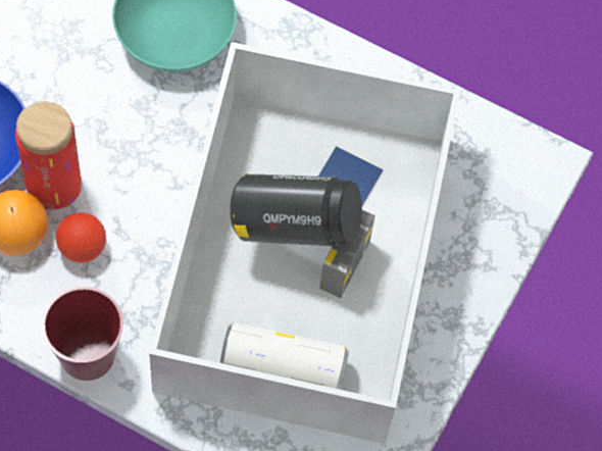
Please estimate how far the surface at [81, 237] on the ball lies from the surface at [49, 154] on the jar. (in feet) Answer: 0.4 feet.
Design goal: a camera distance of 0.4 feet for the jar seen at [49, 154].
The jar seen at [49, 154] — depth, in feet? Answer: 6.6 feet.
